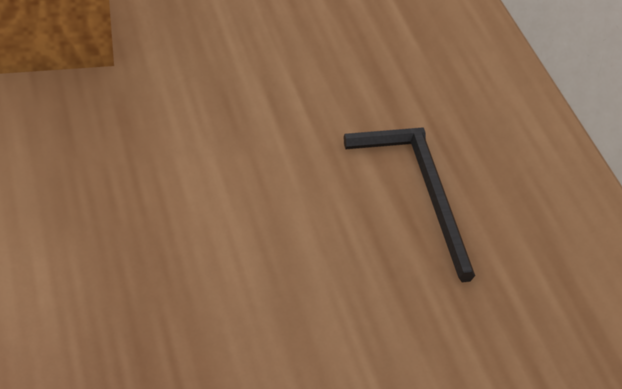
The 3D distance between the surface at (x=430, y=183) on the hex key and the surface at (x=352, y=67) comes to 2.6 inches.
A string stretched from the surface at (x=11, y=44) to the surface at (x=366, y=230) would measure 5.1 inches.
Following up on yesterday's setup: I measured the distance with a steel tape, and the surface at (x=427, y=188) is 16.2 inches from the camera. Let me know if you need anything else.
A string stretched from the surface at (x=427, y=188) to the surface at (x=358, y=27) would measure 3.5 inches.
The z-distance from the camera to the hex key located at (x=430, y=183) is 16.2 inches.
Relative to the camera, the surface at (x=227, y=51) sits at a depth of 18.3 inches.
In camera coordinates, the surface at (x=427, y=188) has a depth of 16.2 inches.
